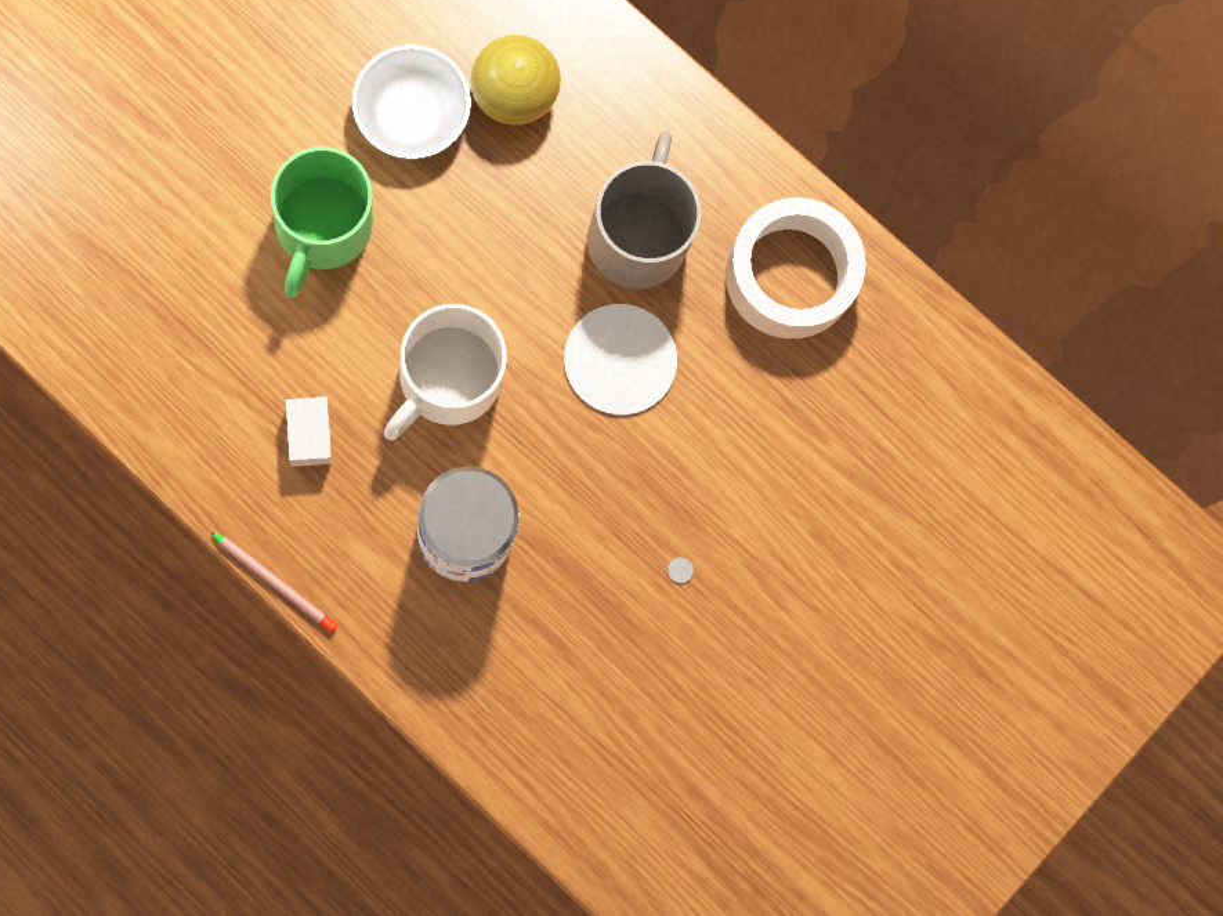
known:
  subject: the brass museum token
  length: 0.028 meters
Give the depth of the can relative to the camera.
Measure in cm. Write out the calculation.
Physical size ≈ 7.3 cm
Edges: (418, 524), (517, 524)
Size in pixels = 517 - 418 = 99 px
Focal length ≈ 2540 px
Distance = focal length · physical size / size in pixels = 2540 · 7.3 / 99 = 187.3 cm
